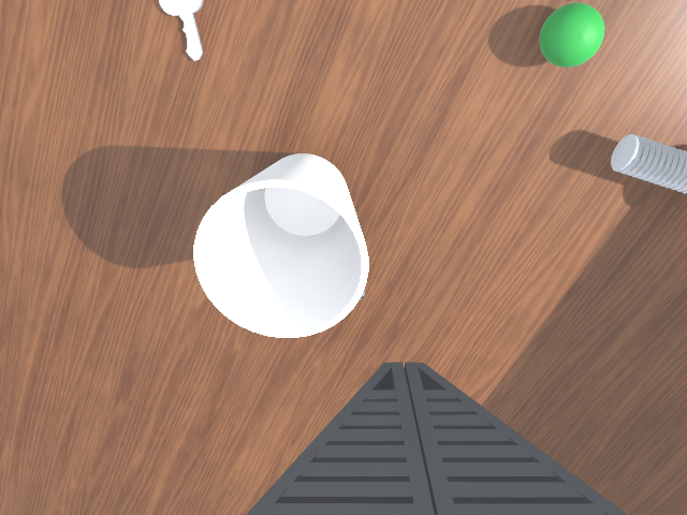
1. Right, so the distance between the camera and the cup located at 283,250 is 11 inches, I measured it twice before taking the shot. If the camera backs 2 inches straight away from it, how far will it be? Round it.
13 inches.
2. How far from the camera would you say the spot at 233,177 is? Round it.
Around 11 inches.
